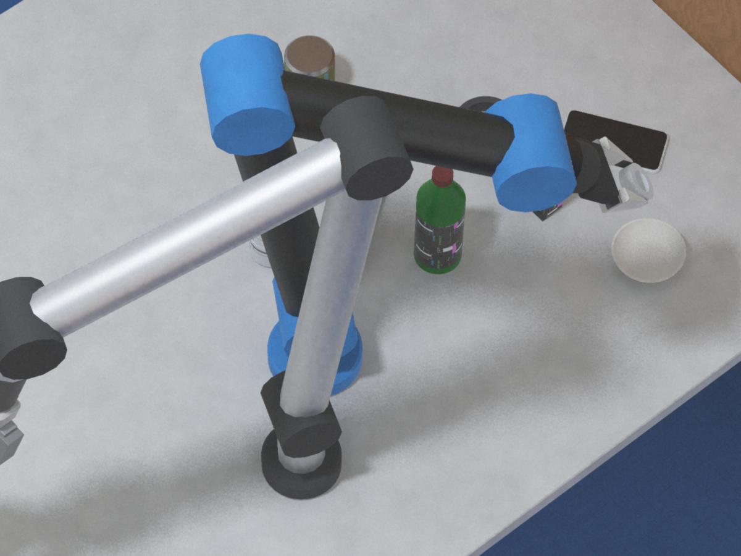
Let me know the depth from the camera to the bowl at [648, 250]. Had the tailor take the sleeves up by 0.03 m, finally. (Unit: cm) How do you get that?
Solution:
Real size ~ 10.6 cm
Edges: (611, 250), (685, 250)
Apparent size = 685 - 611 = 74 px
Focal length ~ 3010 px
Depth = focal length * real size / apparent size = 3010 * 10.6 / 74 = 431.2 cm
